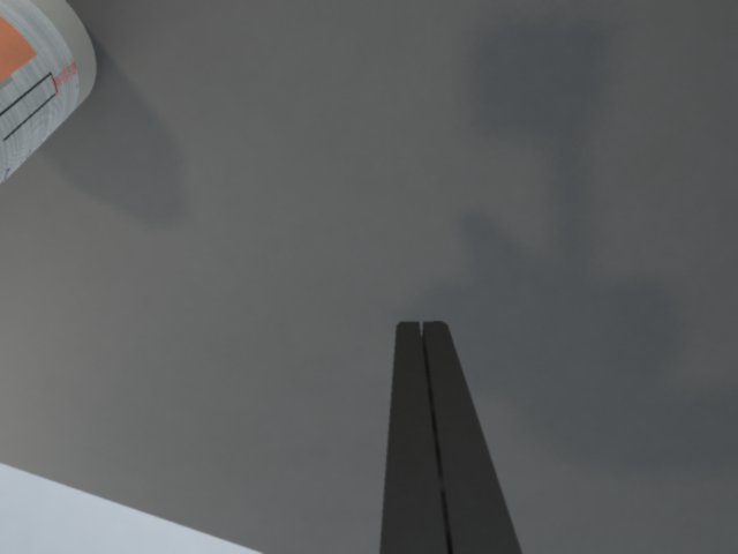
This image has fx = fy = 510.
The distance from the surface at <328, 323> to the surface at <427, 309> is 54 millimeters.
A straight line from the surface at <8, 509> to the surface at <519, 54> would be 2875 millimeters long.
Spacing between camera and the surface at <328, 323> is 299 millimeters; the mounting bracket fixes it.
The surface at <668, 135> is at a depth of 216 millimeters.
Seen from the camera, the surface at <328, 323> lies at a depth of 299 millimeters.
